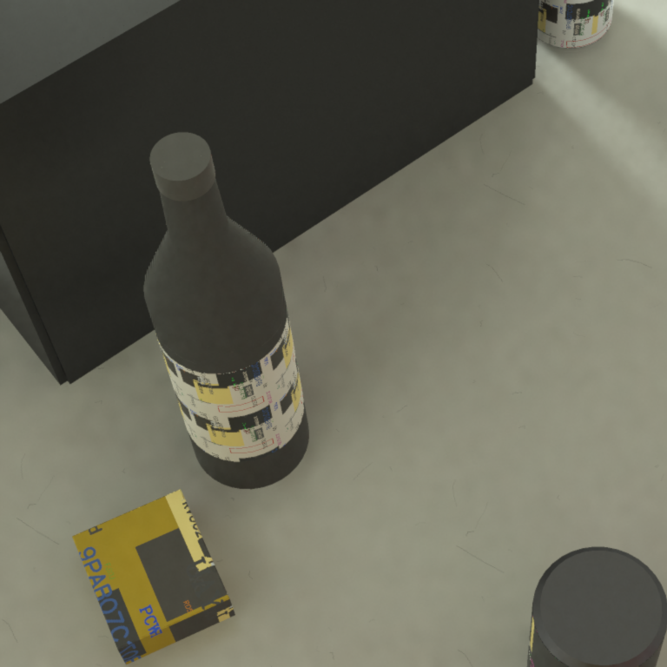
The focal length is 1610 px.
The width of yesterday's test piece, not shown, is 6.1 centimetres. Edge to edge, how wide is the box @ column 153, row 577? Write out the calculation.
Depth ~ 97.1 cm
Endpoints: (98, 600), (208, 551)
Apparent size = sqrt((208 - 98)**2 + (600 - 551)**2) = 120 px
Actual size = depth * apparent size / focal length = 97.1 * 120 / 1610 = 7.2 cm
